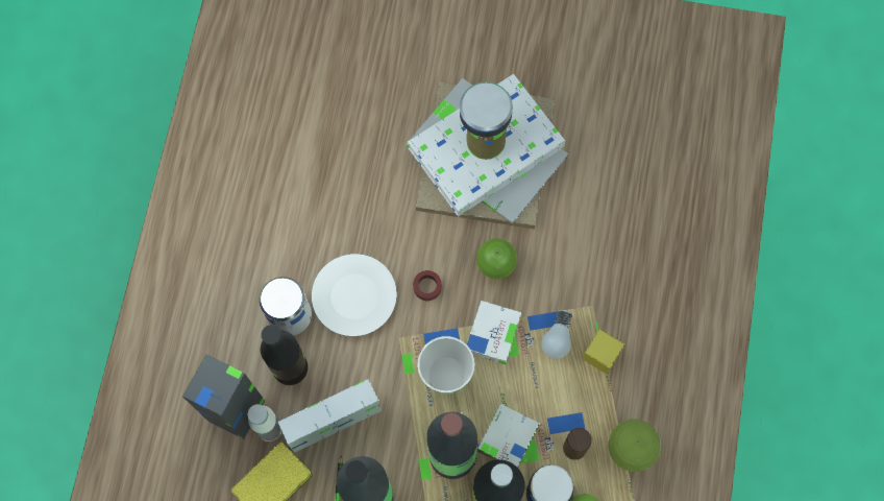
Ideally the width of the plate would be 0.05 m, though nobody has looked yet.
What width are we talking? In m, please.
Approximately 0.14 m.
